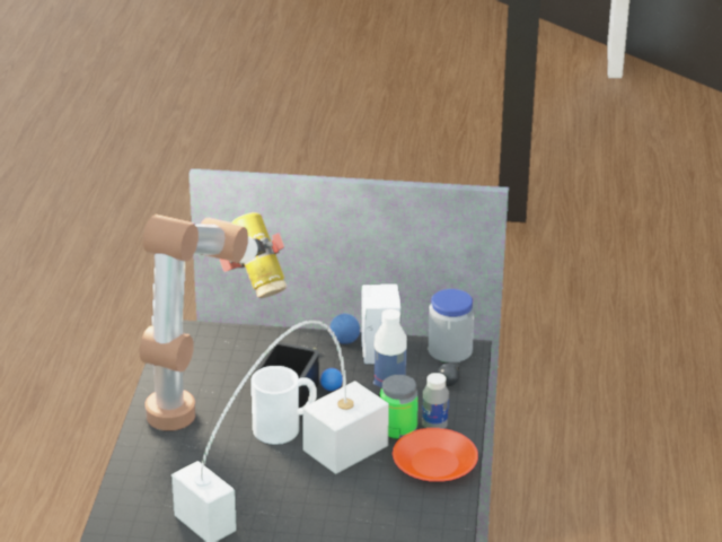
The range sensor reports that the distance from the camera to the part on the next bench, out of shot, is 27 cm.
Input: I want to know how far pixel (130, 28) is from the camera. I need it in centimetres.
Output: 653
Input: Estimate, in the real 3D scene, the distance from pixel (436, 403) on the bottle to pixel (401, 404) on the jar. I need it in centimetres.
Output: 7
